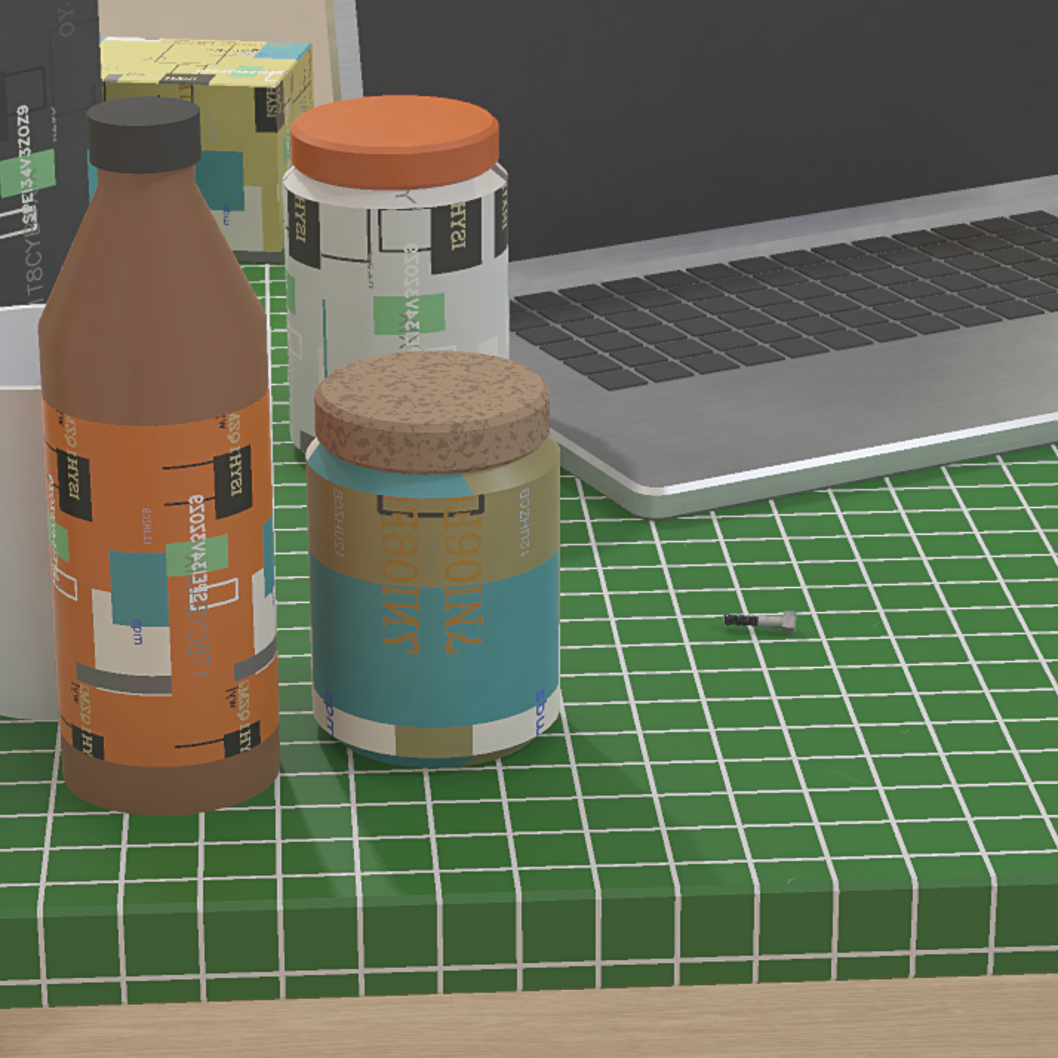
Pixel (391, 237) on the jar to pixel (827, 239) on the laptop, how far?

0.307 metres

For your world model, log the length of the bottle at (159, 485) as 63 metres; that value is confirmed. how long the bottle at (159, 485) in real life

Roughly 0.198 metres. The 63 metres figure must have the wrong number or unit.

